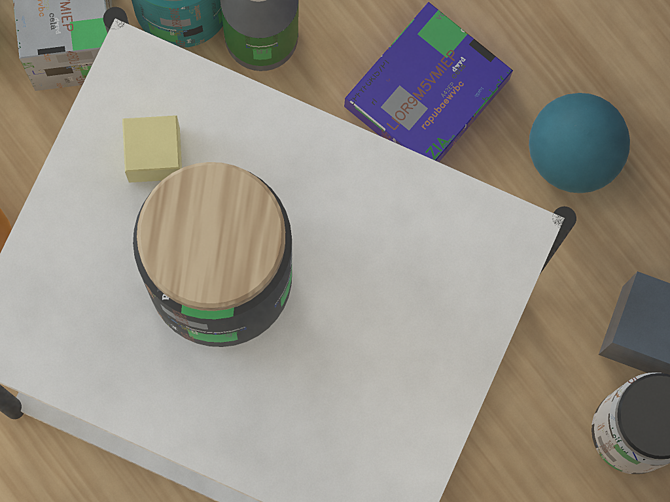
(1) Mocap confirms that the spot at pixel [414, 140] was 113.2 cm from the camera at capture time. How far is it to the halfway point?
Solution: 56.6 cm
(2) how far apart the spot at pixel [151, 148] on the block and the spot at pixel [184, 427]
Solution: 11.8 cm
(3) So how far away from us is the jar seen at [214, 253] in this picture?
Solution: 81.6 cm
